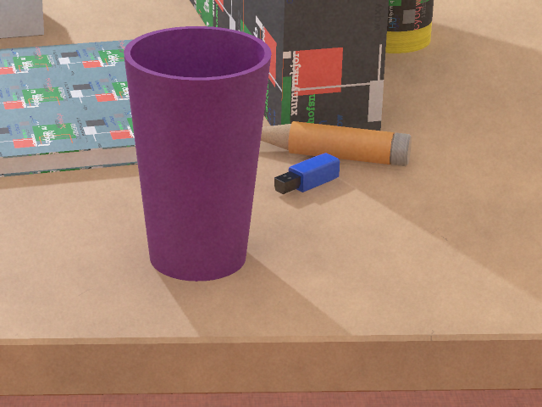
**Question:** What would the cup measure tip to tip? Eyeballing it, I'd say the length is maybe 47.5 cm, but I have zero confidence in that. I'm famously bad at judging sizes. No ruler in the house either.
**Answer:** 11.7 cm

